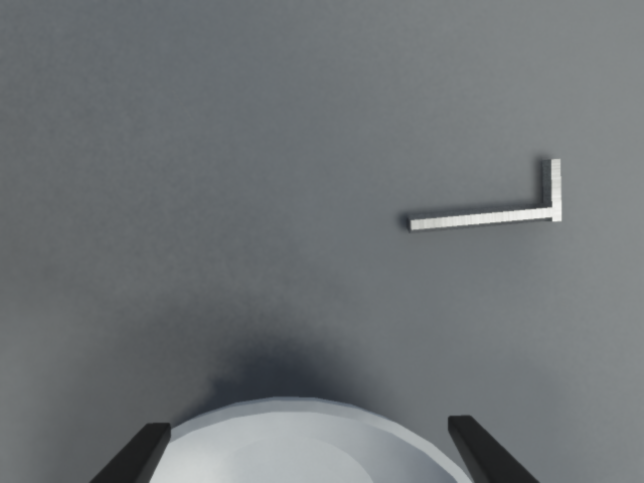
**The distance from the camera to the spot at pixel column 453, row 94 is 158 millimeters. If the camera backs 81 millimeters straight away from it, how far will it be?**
That would be 239 millimeters.

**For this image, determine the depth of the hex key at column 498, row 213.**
158 millimeters from the camera.

